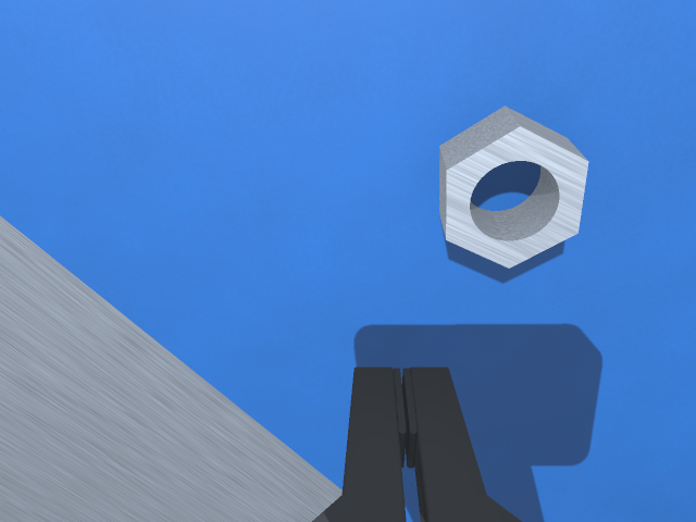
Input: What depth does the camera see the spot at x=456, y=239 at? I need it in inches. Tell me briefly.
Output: Measured from the camera, the spot at x=456, y=239 is 4.4 inches away.
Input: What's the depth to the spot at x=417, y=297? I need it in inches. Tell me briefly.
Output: The distance from the camera to the spot at x=417, y=297 is 5.3 inches.
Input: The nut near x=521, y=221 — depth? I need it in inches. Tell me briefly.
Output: The nut near x=521, y=221 has a depth from the camera of 4.6 inches.
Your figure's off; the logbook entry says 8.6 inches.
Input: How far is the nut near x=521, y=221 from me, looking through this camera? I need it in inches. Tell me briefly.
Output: The distance from the camera to the nut near x=521, y=221 is 8.6 inches.
